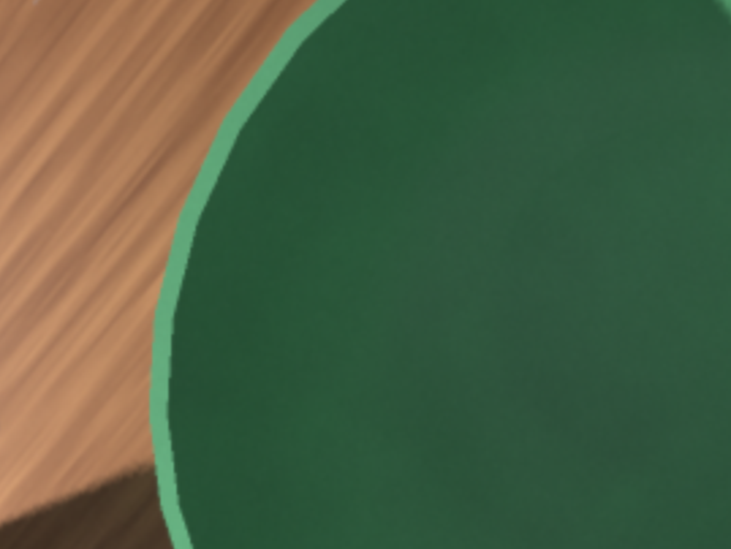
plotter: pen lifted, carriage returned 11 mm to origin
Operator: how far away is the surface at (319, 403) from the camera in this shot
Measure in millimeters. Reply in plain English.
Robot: 248 mm from the camera.
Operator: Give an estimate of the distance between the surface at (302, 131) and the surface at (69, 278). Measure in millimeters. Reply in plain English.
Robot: Looks like 83 mm.
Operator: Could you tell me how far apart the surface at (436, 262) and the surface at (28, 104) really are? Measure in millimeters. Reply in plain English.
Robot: roughly 93 mm
